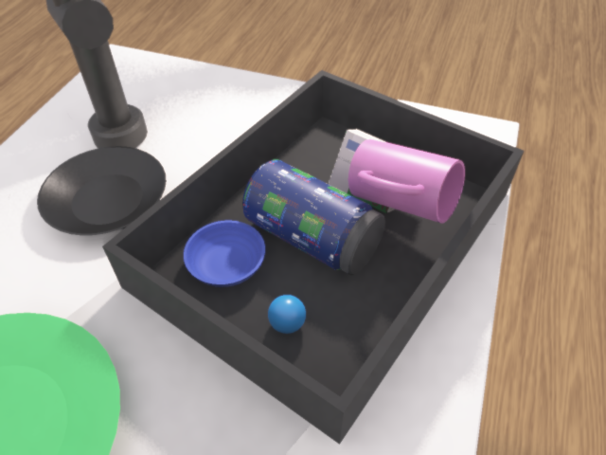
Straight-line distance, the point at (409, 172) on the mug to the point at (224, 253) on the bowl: 23 centimetres.
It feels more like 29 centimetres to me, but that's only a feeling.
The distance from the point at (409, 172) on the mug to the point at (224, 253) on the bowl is 23 centimetres.
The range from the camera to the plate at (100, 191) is 71 centimetres.
